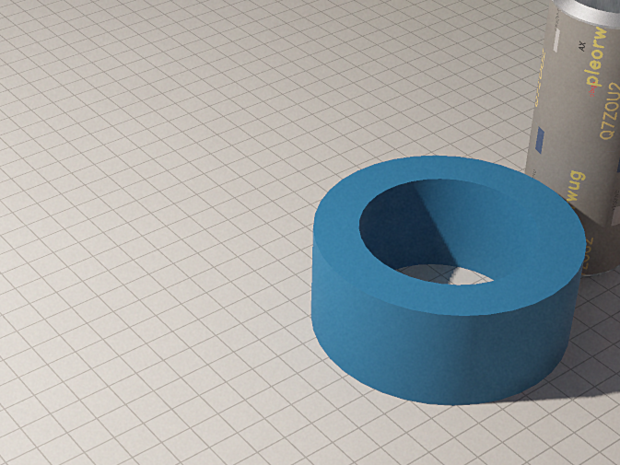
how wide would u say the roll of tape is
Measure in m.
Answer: About 0.109 m.
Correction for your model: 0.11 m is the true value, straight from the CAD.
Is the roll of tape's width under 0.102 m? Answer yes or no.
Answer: No.
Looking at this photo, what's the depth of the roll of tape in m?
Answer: About 0.506 m.
